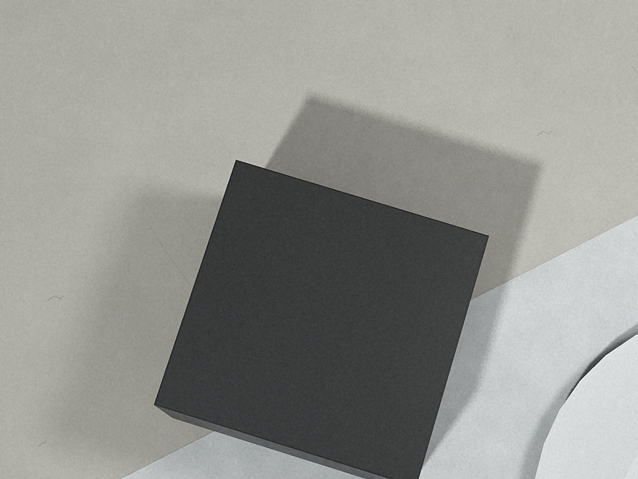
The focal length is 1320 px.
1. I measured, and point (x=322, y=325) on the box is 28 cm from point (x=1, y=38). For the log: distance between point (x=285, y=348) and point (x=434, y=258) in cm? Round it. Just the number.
9
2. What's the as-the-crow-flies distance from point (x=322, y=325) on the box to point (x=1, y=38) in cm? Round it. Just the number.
28
